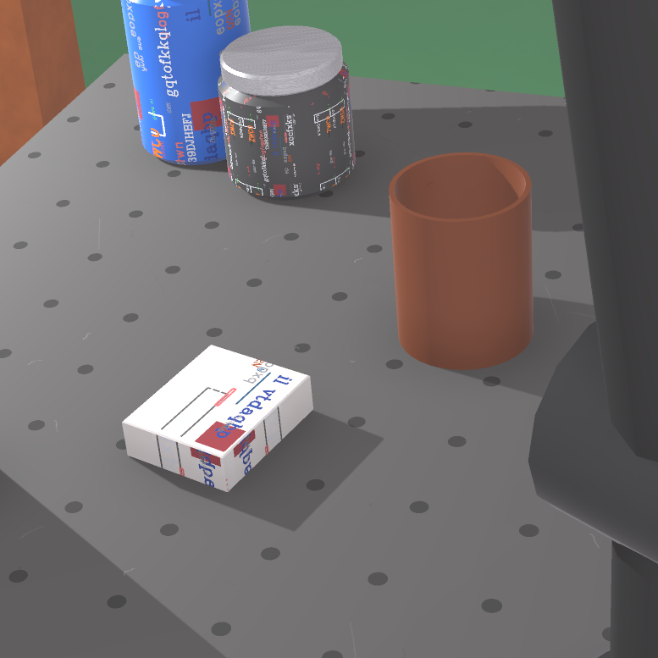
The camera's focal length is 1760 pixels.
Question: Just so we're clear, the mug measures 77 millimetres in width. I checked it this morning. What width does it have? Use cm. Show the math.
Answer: True size = 7.7 cm (from the question)
There's nothing to calculate: the width is 7.7 cm.
